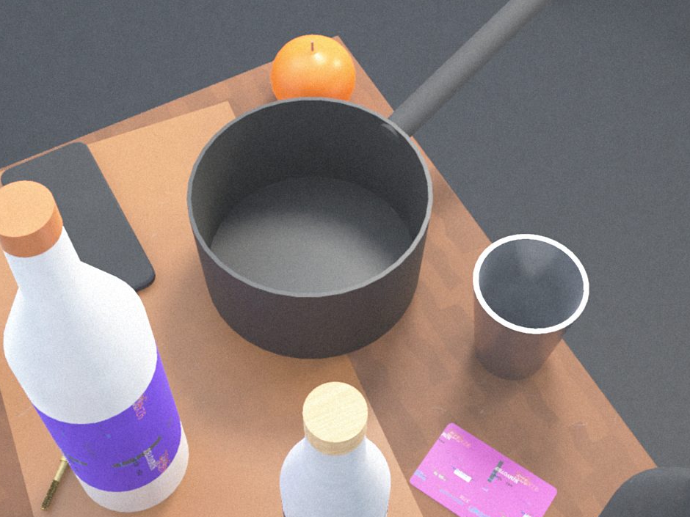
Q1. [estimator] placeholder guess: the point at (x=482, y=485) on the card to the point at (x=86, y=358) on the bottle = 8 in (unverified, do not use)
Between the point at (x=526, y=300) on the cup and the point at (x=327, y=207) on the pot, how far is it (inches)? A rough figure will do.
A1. about 7 in

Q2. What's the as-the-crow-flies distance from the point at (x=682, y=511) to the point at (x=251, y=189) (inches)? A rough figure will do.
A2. about 18 in

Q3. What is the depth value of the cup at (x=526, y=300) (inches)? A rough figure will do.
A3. about 29 in

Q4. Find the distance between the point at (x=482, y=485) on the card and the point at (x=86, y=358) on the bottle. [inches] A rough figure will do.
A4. about 12 in

